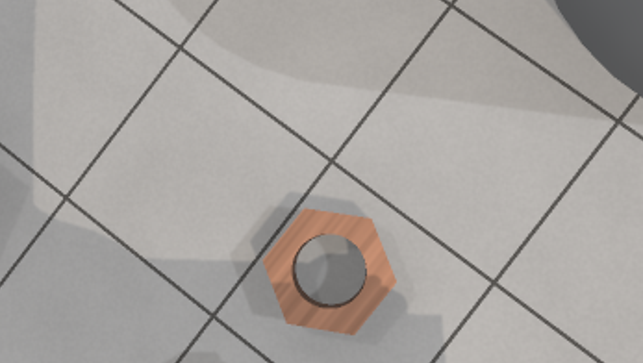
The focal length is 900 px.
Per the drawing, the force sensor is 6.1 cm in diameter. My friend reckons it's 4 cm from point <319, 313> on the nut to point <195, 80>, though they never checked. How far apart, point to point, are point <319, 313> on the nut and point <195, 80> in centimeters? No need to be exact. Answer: About 5 cm.
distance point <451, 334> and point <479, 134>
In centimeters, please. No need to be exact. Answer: About 3 cm.
